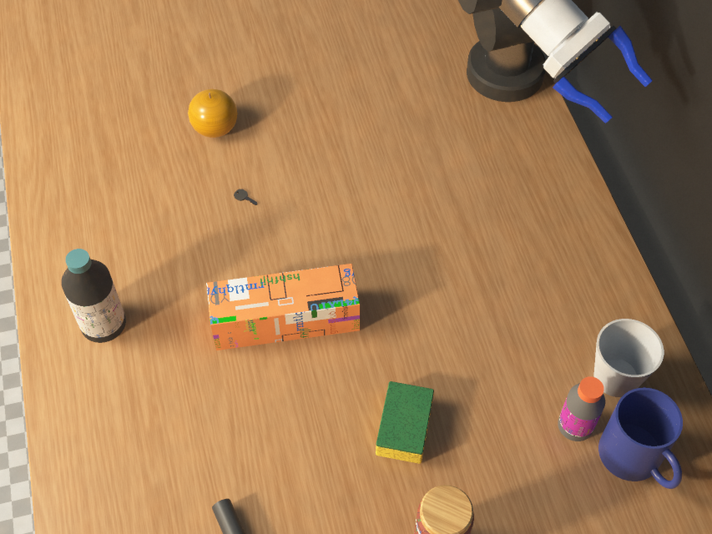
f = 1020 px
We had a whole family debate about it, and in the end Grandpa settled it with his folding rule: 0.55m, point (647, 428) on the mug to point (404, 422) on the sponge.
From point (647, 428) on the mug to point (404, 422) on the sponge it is 0.55m.
